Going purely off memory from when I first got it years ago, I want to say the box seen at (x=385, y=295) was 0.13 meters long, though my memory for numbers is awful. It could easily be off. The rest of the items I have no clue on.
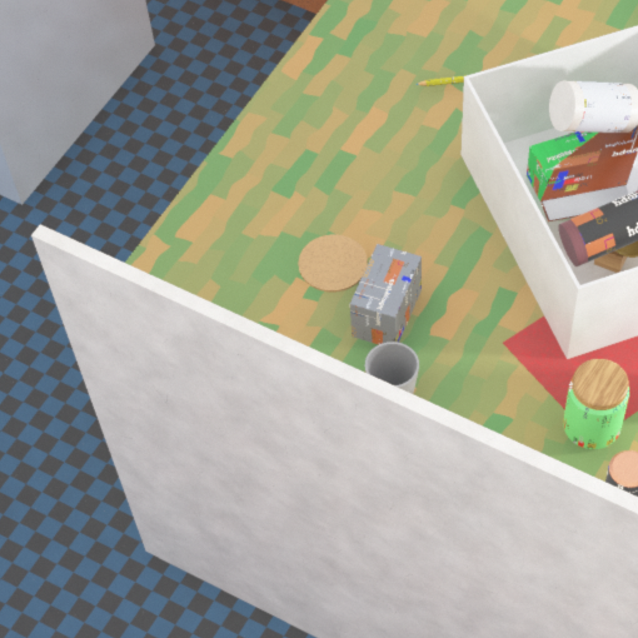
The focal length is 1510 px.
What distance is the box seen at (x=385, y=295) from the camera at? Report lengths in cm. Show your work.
True size ~ 13.6 cm
Edges: (366, 341), (404, 252)
Apparent size = sqrt((404 - 366)**2 + (341 - 252)**2) = 97 px
Depth = focal length * true size / apparent size = 1510 * 13.6 / 97 = 211.7 cm
